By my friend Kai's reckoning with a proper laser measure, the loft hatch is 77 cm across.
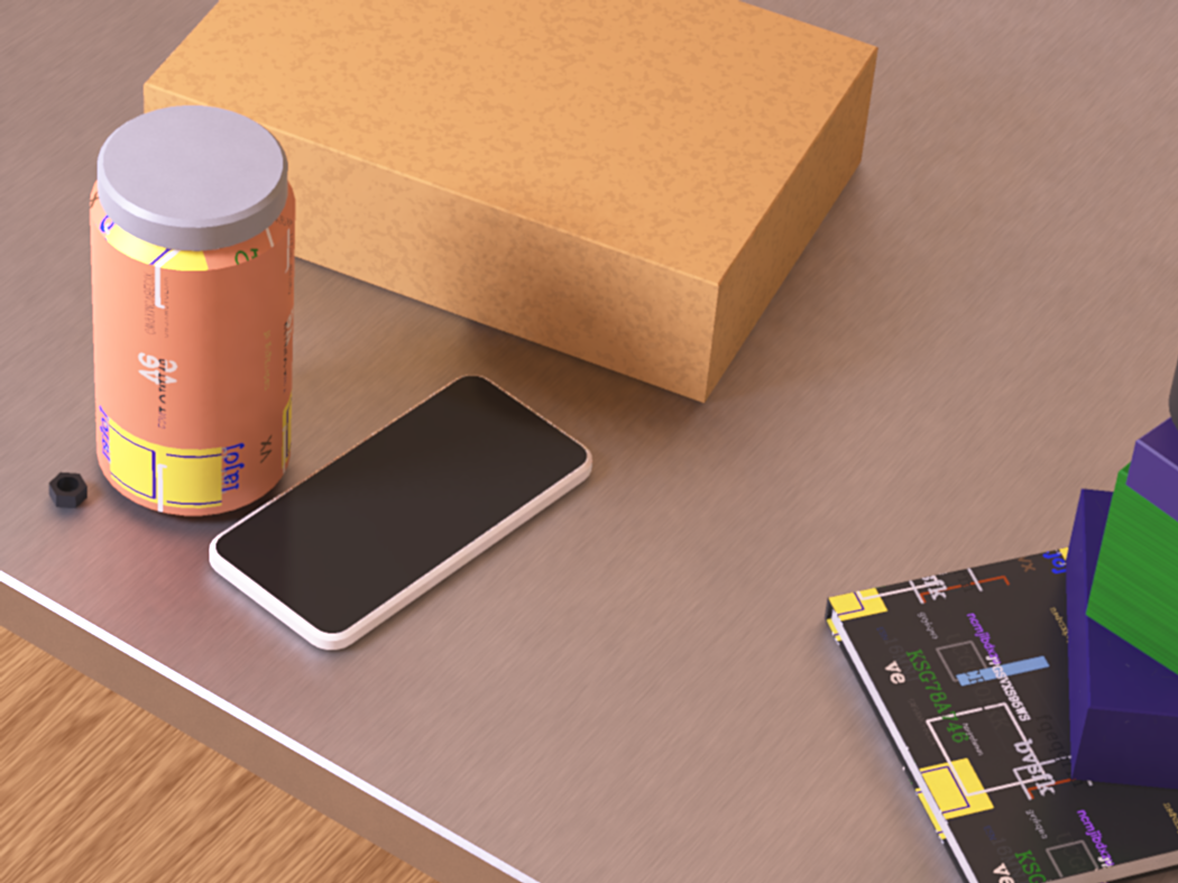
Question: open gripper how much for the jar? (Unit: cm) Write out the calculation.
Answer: Depth ≈ 142.7 cm
Endpoints: (93, 310), (293, 310)
Apparent size = 293 - 93 = 200 px
Focal length ≈ 3830 px
Physical size = depth × apparent size / focal length = 142.7 × 200 / 3830 = 7.5 cm
